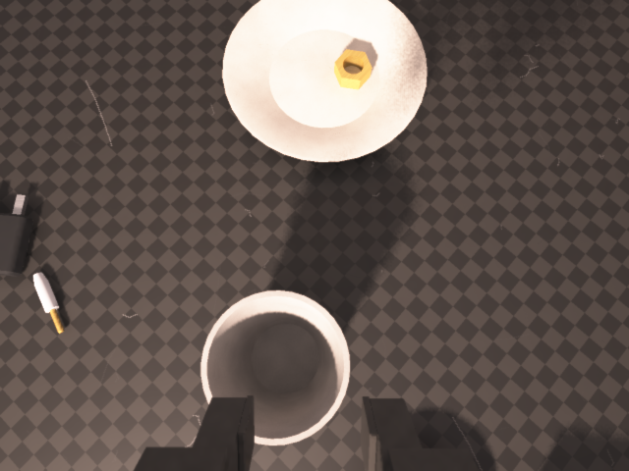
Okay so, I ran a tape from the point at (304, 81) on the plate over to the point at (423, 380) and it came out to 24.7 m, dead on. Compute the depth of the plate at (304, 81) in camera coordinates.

About 35.9 cm

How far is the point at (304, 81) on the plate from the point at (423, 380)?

Roughly 24.7 cm. The 24.7 m figure must have the wrong number or unit.

